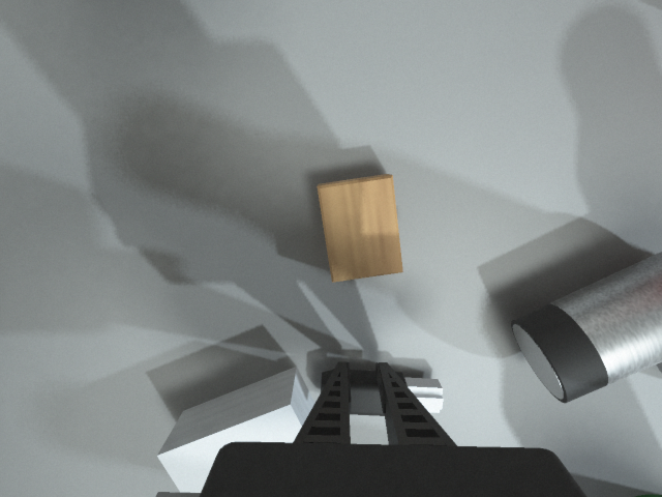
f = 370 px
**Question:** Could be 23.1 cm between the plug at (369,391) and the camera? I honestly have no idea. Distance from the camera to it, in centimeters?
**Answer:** roughly 14.8 centimetres

